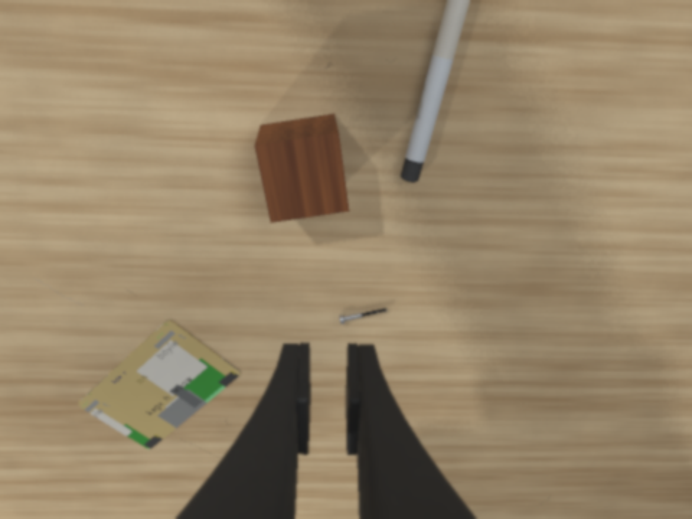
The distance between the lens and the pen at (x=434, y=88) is 24cm.
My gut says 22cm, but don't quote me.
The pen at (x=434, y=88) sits 24cm from the camera.
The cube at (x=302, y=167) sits 22cm from the camera.
